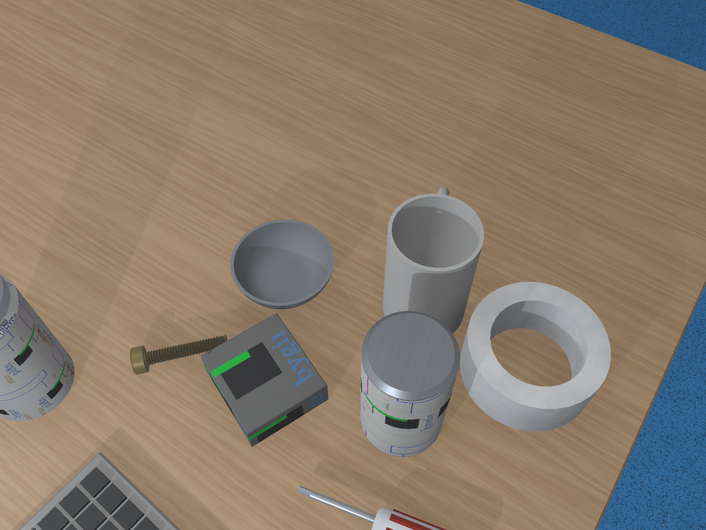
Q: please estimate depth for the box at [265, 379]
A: The camera is separated from the box at [265, 379] by 543 mm.
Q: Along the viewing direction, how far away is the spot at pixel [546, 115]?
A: The spot at pixel [546, 115] sits 745 mm from the camera.
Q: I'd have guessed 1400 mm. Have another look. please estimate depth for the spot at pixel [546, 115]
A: Measured from the camera, the spot at pixel [546, 115] is 745 mm away.
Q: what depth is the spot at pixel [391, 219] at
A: The range from the camera to the spot at pixel [391, 219] is 524 mm.
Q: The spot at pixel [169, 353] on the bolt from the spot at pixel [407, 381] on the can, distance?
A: The distance from the spot at pixel [169, 353] on the bolt to the spot at pixel [407, 381] on the can is 229 mm.
